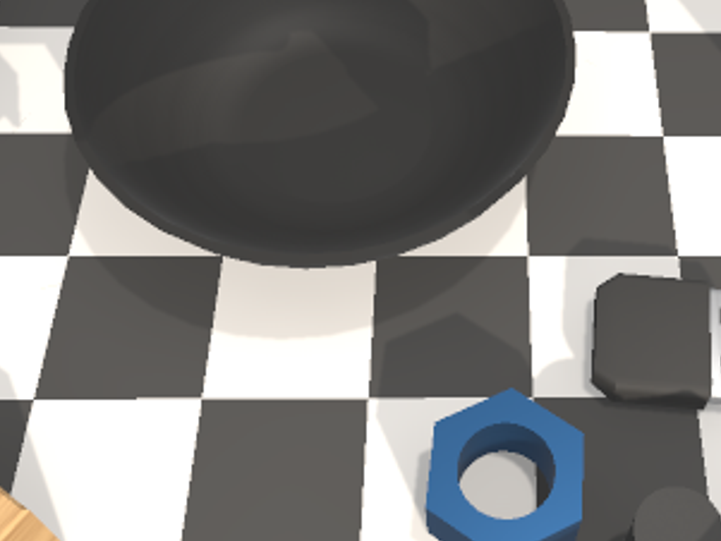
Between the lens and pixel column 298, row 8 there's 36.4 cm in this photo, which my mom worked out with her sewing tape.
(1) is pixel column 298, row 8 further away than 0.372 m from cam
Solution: no
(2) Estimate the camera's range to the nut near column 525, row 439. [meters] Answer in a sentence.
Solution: The nut near column 525, row 439 has a depth from the camera of 0.279 m.
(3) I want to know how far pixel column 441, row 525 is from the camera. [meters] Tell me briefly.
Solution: The scene depth at pixel column 441, row 525 is 0.268 m.
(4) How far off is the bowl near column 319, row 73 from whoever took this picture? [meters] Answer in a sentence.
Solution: The distance from the camera to the bowl near column 319, row 73 is 0.356 m.
